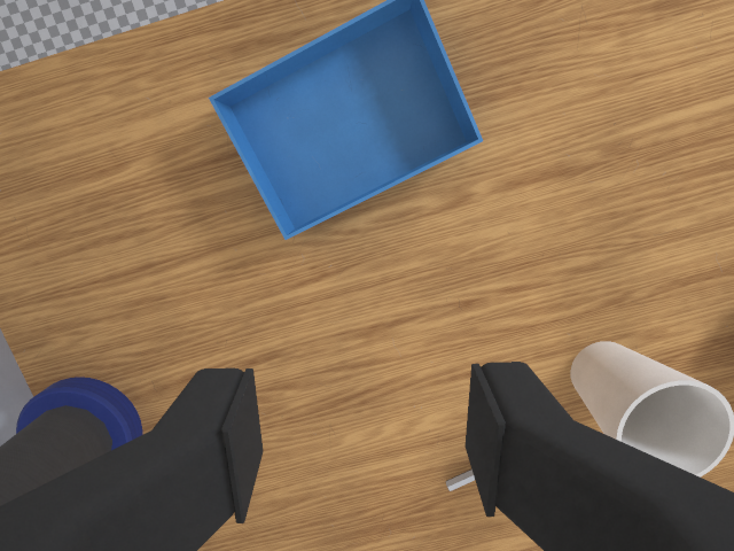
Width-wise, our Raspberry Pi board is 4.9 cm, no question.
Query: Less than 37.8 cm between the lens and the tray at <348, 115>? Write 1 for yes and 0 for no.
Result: 1
